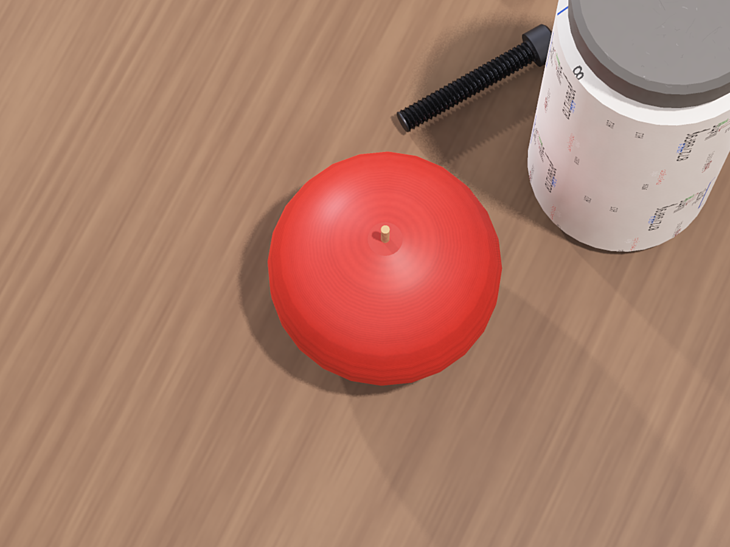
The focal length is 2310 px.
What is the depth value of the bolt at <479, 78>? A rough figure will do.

76 cm

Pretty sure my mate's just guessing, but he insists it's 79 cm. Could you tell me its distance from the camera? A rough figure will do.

76 cm

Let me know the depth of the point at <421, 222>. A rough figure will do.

69 cm

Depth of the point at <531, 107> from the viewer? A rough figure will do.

77 cm

